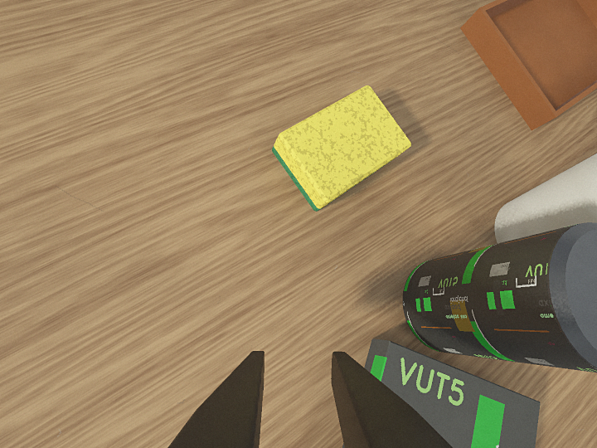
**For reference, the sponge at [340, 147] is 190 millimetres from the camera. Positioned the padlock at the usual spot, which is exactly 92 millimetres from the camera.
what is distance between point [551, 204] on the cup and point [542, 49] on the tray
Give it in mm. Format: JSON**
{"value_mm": 163}

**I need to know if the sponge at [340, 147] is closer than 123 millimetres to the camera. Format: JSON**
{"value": false}

